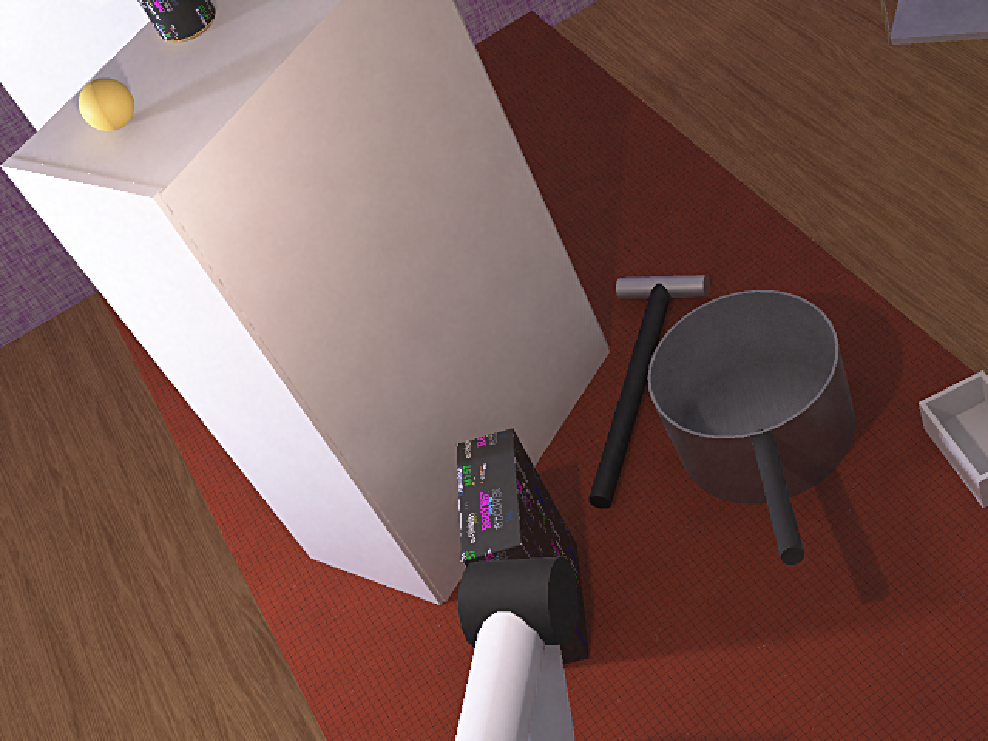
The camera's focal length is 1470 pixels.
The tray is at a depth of 58.8 inches.
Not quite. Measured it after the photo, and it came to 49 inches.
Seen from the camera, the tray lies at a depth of 49 inches.
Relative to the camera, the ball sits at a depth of 38.7 inches.
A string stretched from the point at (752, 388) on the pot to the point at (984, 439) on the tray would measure 8.7 inches.
